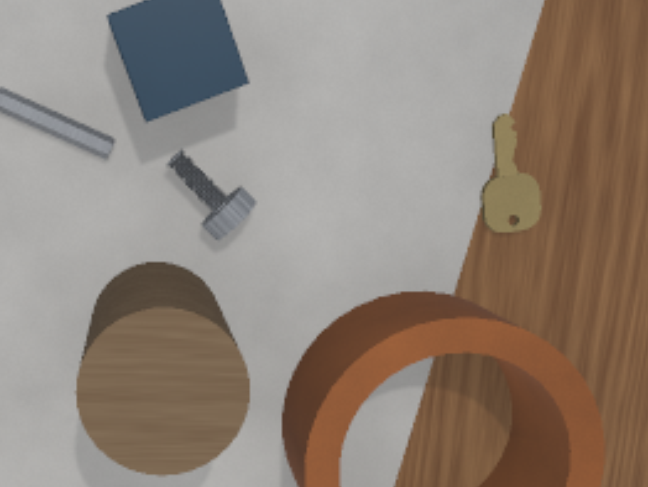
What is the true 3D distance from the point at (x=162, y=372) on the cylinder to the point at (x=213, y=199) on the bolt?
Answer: 8.6 centimeters
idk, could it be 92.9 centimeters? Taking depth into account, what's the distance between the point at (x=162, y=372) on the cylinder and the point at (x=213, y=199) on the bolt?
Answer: 8.6 centimeters
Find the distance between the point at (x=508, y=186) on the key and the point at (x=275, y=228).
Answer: 8.4 centimeters
